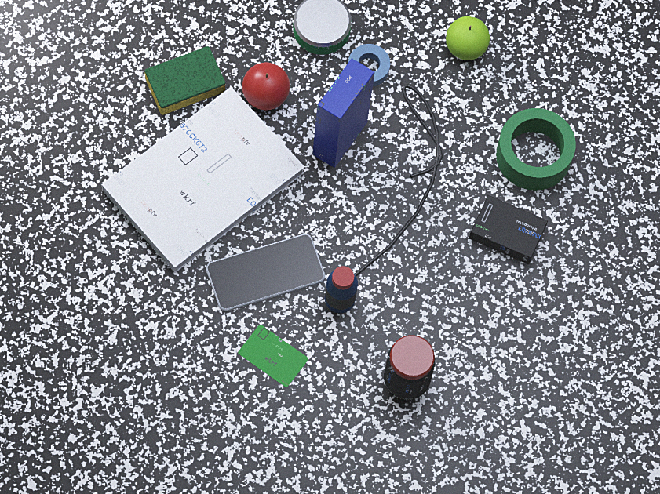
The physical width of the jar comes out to 6 cm.
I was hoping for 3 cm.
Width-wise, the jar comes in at 6 cm.
